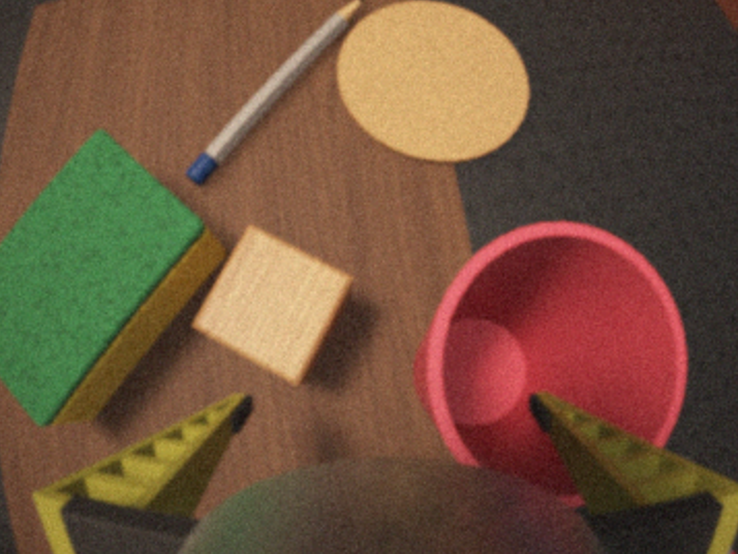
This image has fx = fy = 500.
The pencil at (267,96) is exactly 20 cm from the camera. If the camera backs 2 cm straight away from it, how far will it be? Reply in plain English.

Going by the figure you gave, it's 22 cm.

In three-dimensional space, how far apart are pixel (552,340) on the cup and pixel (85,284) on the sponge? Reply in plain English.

16 cm

